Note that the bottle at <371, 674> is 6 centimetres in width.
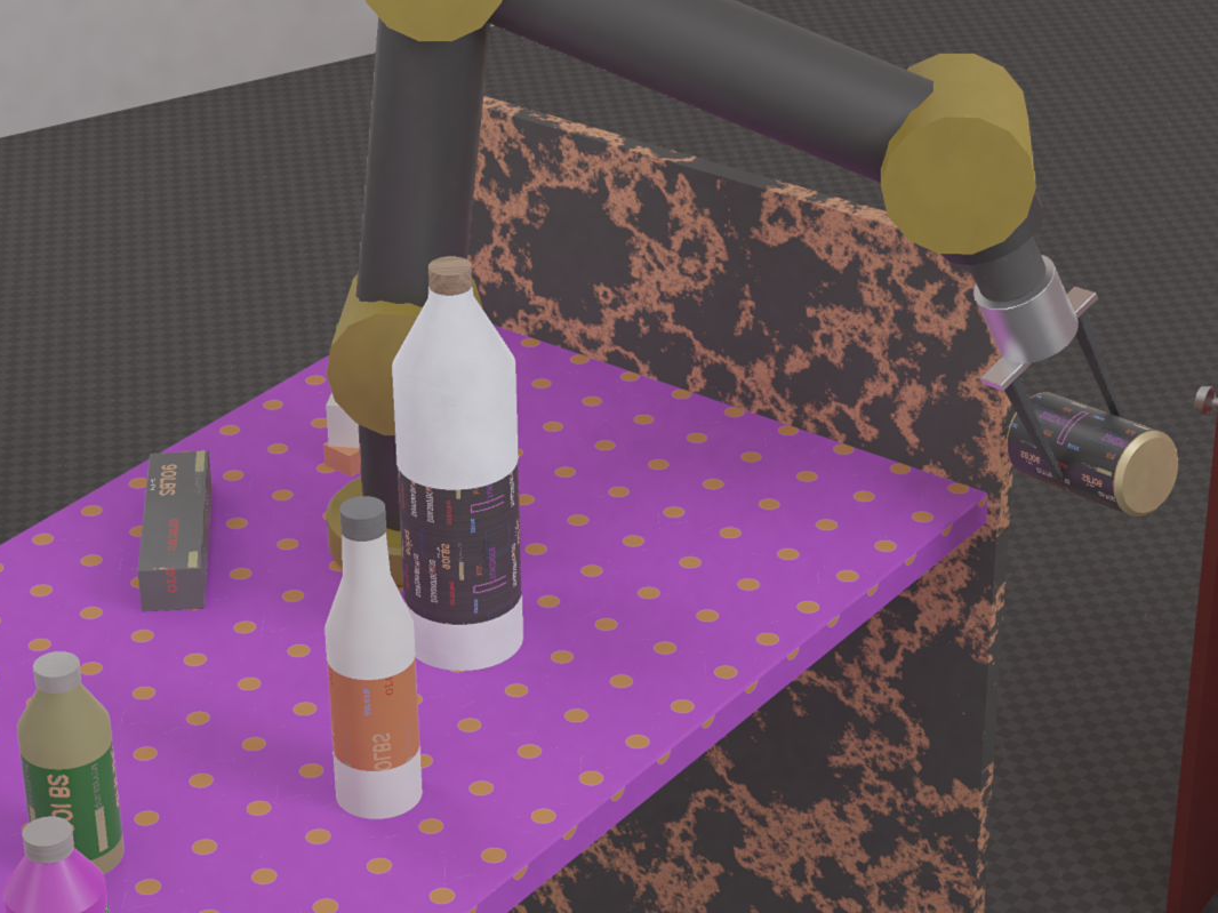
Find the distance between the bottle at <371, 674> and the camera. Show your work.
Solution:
Real size ≈ 6.0 cm (your figure)
Edge pixels: (326, 660), (415, 654)
Size in the image = √((415 − 326)² + (660 − 654)²) = 89 px
Focal length ≈ 3030 px
Depth = focal length × real size / size in the image = 3030 × 6.0 / 89 = 204.3 cm
